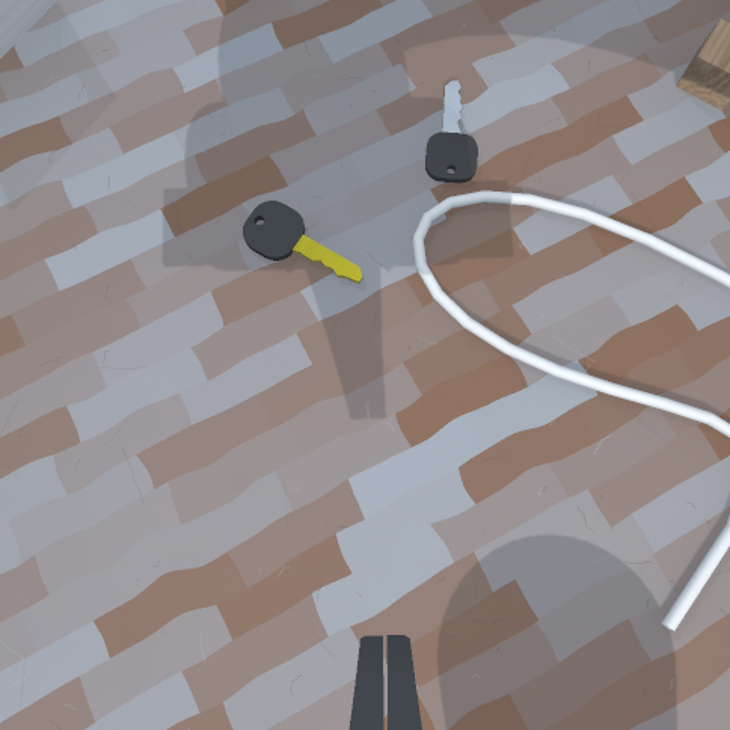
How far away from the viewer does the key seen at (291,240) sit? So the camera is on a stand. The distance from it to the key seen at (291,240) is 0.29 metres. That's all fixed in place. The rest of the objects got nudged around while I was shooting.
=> 0.29 metres
